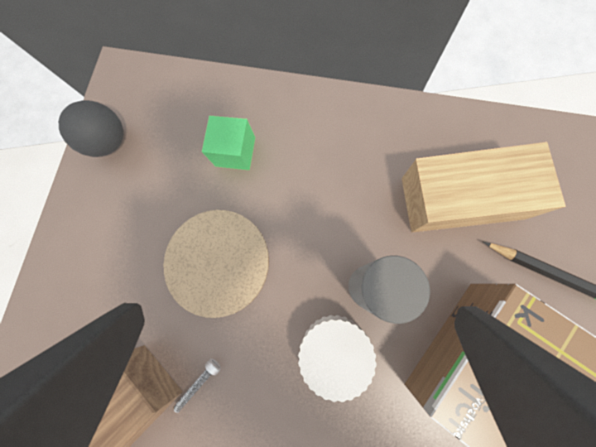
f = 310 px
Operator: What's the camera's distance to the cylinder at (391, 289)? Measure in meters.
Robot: 0.16m
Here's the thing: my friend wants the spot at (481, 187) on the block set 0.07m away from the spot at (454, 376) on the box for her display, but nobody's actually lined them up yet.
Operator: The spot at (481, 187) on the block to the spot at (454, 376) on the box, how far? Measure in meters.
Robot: 0.12m
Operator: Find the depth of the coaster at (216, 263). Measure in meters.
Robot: 0.25m
